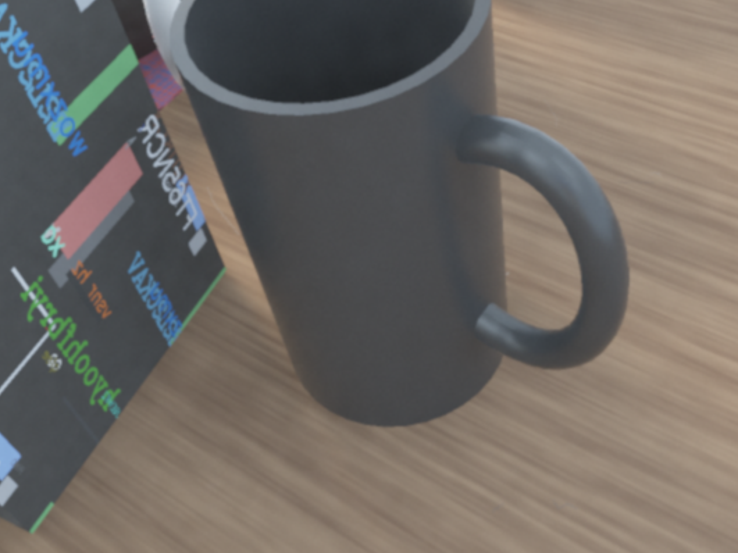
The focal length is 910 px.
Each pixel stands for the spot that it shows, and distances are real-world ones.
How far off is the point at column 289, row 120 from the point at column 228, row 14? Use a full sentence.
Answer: From the point at column 228, row 14 to the point at column 289, row 120 it is 2 inches.
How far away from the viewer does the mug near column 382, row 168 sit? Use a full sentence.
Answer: The mug near column 382, row 168 is at a depth of 6.9 inches.
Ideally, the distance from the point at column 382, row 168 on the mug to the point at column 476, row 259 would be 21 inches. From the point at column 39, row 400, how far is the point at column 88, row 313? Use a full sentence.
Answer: The segment joining the point at column 39, row 400 and the point at column 88, row 313 has a length of 1 inch.
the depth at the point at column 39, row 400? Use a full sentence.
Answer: Measured from the camera, the point at column 39, row 400 is 9.2 inches away.
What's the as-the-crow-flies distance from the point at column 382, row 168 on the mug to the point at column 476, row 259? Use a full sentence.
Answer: Measured in 3D, the distance from the point at column 382, row 168 on the mug to the point at column 476, row 259 is 1.8 inches.
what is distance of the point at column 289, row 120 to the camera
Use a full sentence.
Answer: Along the camera's viewing axis, the point at column 289, row 120 is 6.5 inches out.
